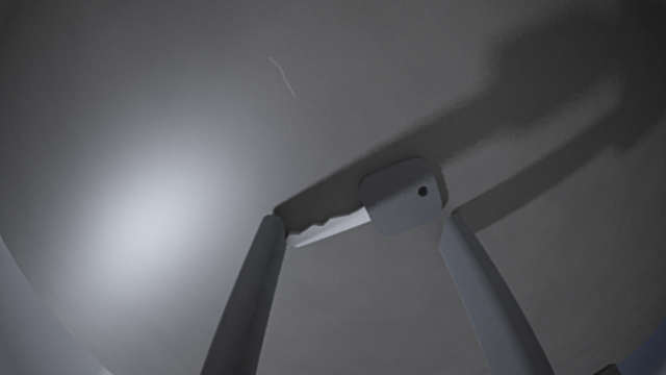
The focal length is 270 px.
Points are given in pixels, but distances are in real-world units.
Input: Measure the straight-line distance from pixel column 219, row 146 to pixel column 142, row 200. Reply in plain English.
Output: I get 51 mm.
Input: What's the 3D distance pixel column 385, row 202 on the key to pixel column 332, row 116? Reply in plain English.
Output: roughly 34 mm
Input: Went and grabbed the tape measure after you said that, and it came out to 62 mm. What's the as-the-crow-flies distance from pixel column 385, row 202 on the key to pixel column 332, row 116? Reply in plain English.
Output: It comes to 62 mm.
